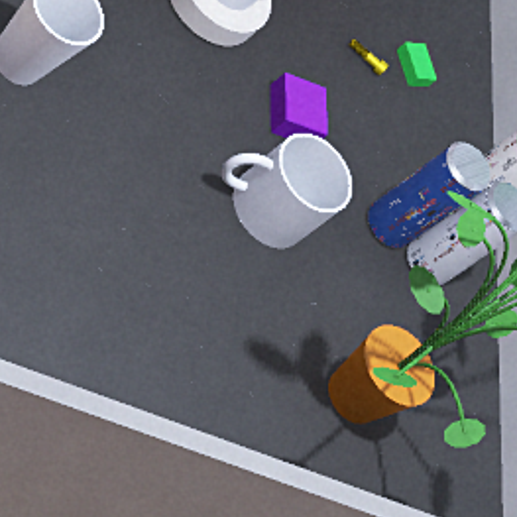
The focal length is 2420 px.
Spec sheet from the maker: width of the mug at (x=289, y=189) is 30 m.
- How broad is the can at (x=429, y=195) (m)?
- Looks like 0.05 m.
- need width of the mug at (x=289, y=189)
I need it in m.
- That 30 m doesn't fit this picture. I'd estimate 0.11 m.
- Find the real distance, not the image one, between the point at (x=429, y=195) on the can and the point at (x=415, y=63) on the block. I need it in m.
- Straight line: 0.24 m.
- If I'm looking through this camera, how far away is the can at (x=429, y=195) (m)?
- Around 2.33 m.
